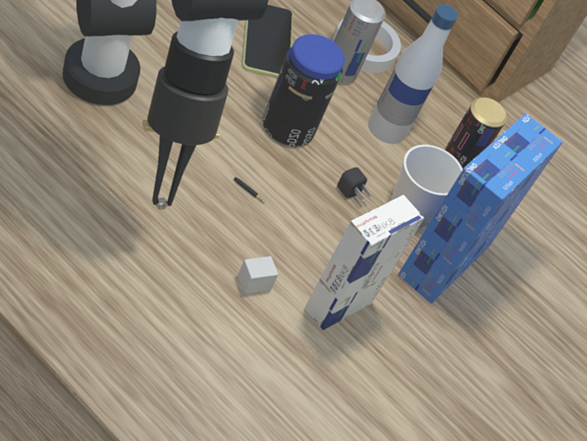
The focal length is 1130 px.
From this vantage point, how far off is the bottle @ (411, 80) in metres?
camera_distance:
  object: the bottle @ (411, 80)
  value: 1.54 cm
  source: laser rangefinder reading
Roughly 1.54 m. The 1.54 cm figure must have the wrong number or unit.
